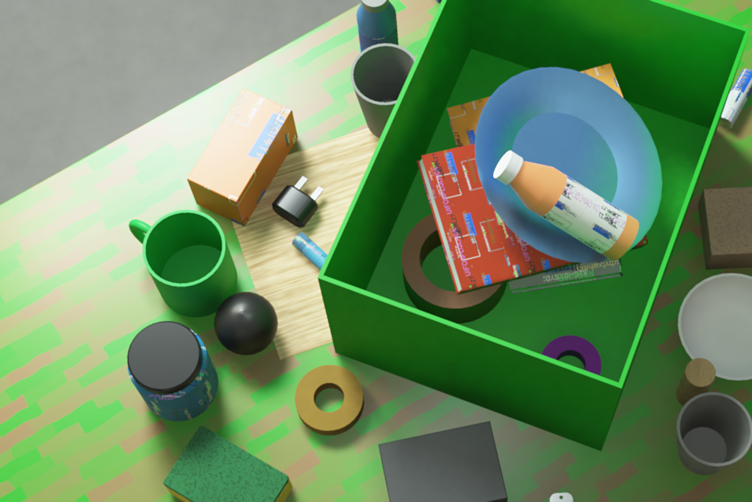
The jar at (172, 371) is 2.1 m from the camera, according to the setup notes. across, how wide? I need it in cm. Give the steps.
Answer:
Depth ~ 210.0 cm (given)
Edge pixels: (136, 388), (208, 353)
Apparent span = sqrt((208 - 136)**2 + (388 - 353)**2) = 80 px
Focal length ~ 1540 px
Physical span = depth * apparent span / focal length = 210.0 * 80 / 1540 = 10.9 cm
